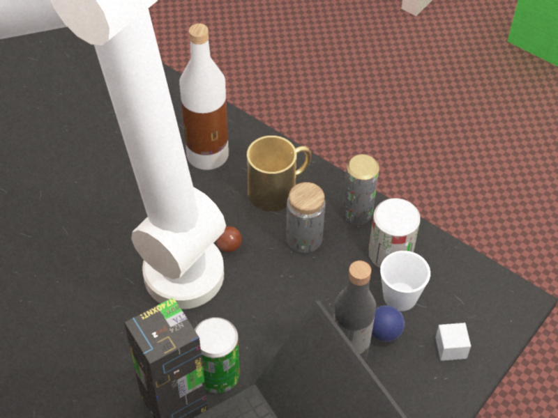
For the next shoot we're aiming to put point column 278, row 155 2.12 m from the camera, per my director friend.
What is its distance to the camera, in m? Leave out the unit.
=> 1.72
